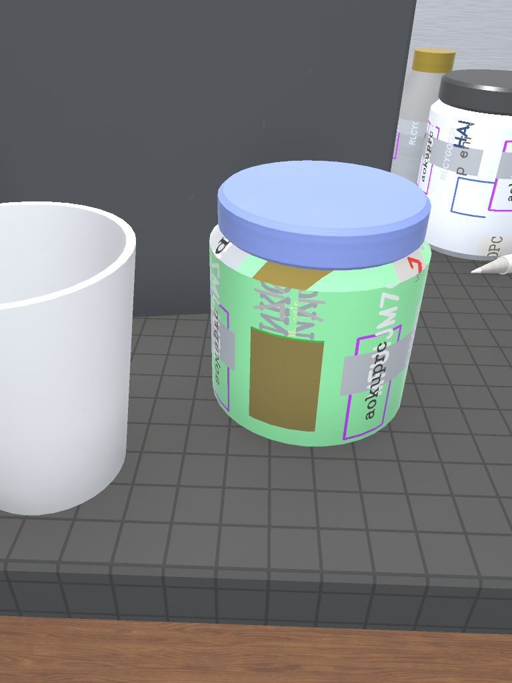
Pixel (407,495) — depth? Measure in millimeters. 213 millimeters
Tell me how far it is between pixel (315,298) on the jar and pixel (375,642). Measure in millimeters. 1045 millimeters
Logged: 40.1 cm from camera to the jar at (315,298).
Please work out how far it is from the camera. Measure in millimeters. 401 millimeters
